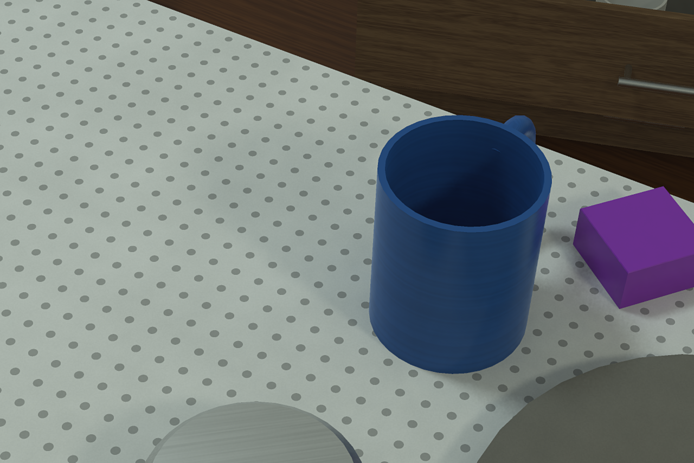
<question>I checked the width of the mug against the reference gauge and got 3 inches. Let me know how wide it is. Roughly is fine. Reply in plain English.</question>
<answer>3 inches wide.</answer>
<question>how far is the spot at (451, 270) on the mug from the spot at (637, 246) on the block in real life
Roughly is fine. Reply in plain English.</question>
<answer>Straight line: 5 inches.</answer>
